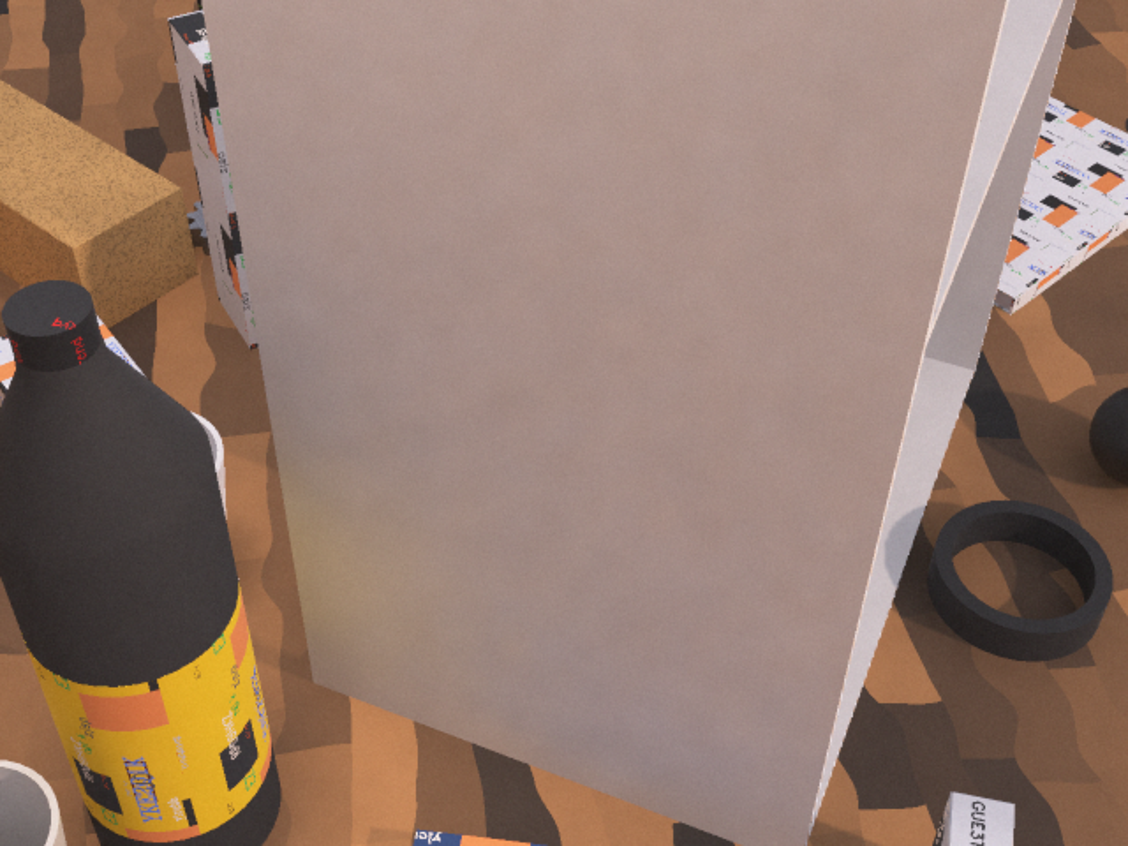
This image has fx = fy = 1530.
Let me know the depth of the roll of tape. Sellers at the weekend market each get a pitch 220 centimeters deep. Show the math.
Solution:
Physical size ≈ 9.2 cm
Endpoints: (932, 552), (1105, 609)
Size in the image = sqrt((1105 - 932)^2 + (609 - 552)^2) = 182 px
Distance = focal length * physical size / size in the image = 1530 * 9.2 / 182 = 77.3 cm
